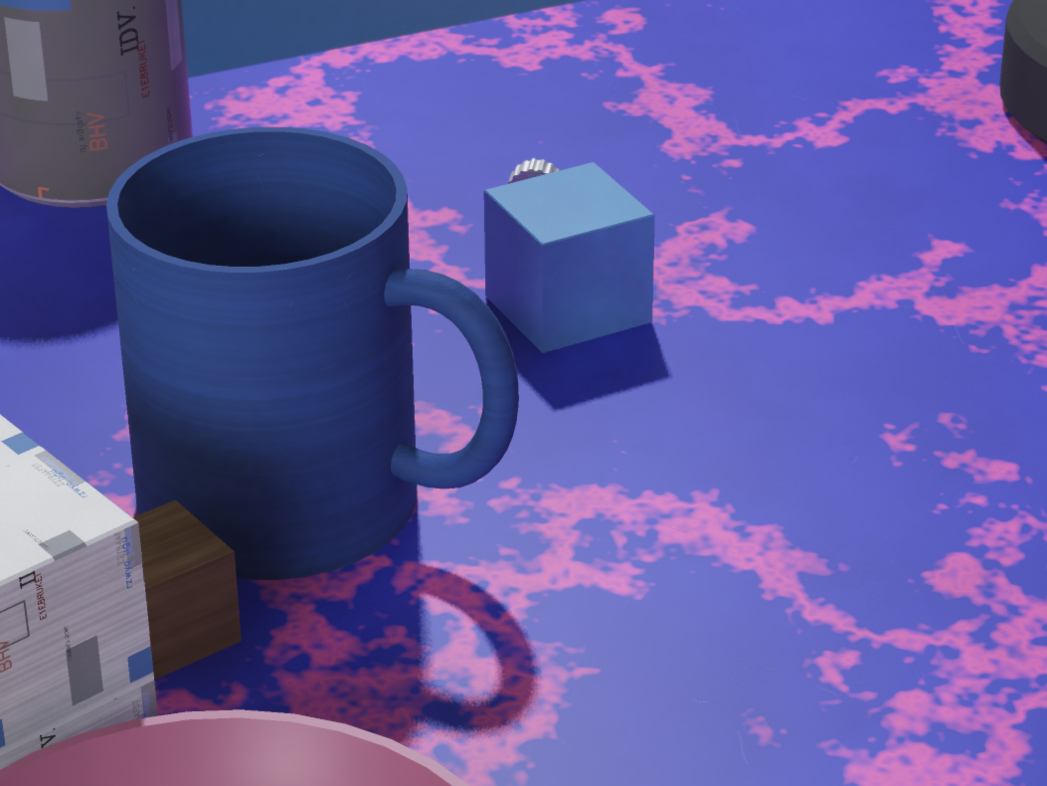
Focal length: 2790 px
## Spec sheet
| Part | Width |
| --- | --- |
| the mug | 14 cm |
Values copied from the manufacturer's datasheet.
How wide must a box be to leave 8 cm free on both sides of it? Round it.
That would be 30 cm.
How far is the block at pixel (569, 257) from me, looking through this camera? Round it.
The camera is 113 cm from the block at pixel (569, 257).
